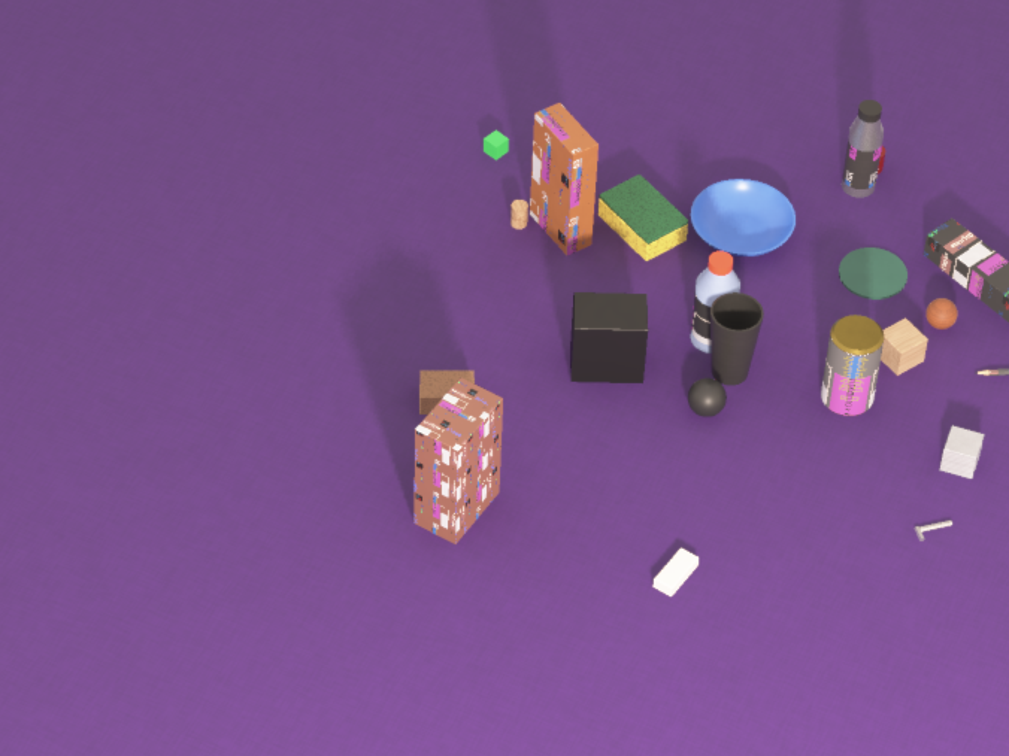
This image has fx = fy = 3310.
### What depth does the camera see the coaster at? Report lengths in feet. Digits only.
14

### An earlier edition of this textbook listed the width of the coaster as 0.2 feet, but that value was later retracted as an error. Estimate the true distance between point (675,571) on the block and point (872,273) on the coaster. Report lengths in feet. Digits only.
1.9

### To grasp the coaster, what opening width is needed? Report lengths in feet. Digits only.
0.3

